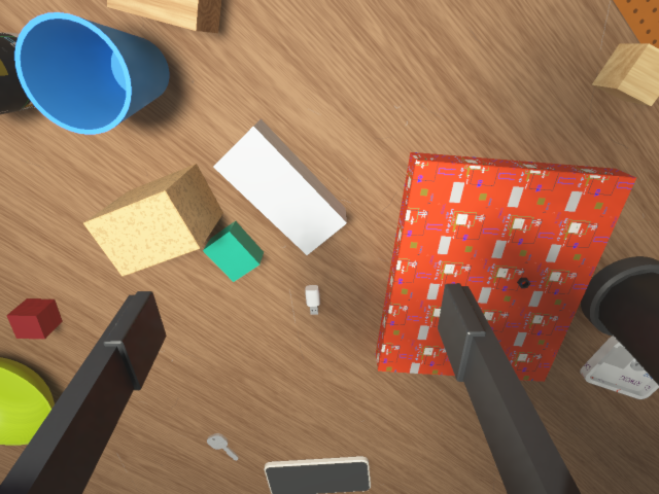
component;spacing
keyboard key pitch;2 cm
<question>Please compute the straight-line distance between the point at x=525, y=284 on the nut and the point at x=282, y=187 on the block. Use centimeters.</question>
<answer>24.8</answer>
